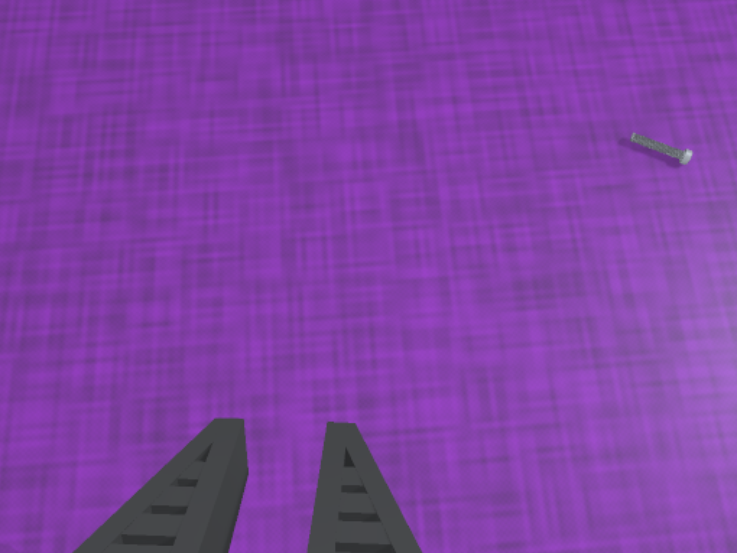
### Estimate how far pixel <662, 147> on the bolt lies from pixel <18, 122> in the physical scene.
20 cm

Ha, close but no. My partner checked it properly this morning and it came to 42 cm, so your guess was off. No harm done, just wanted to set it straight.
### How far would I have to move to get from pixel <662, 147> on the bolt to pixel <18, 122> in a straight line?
42 cm

